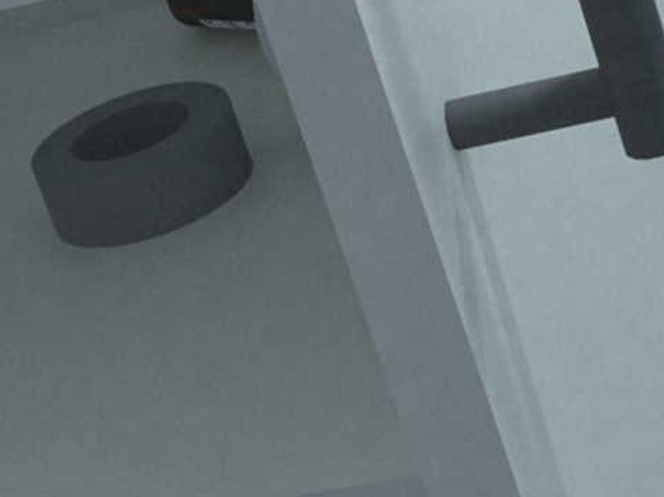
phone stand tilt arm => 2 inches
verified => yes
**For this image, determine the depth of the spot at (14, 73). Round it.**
40 inches

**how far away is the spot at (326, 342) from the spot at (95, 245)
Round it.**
4 inches

